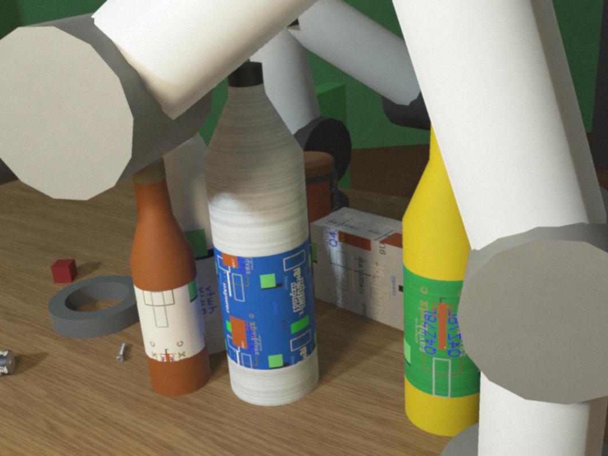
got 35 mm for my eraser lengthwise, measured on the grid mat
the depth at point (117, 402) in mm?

About 679 mm.

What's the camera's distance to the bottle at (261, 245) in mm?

About 596 mm.

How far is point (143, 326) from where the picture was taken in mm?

About 665 mm.

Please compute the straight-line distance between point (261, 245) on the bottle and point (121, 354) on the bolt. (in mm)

About 250 mm.

